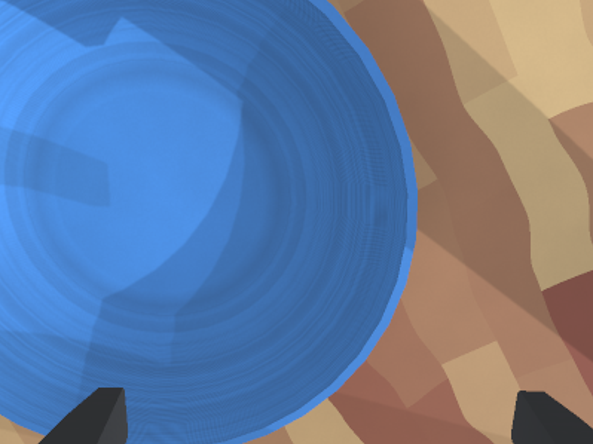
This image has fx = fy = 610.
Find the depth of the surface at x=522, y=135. Depth: 212 mm.
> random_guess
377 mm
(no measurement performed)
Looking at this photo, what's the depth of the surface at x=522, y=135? Depth: 212 mm.
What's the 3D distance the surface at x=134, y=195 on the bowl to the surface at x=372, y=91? Looks like 92 mm.
